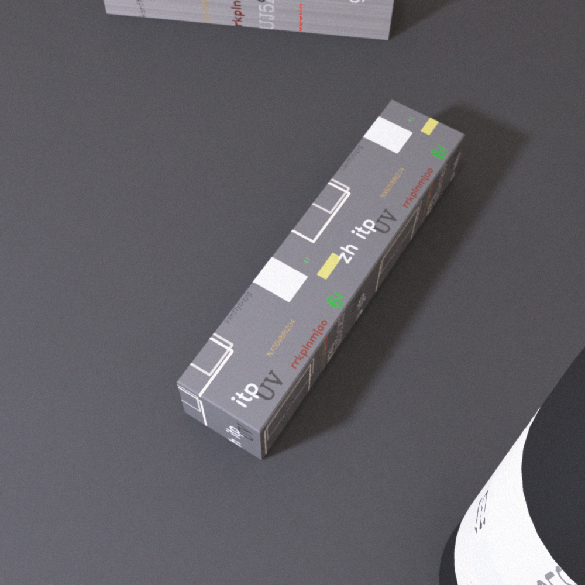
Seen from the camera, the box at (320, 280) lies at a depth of 0.408 meters.
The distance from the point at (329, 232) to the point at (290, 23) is 0.177 meters.
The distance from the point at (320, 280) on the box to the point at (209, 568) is 0.14 meters.
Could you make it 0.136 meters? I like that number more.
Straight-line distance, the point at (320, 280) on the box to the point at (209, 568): 0.14 meters.
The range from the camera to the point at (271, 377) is 0.384 meters.
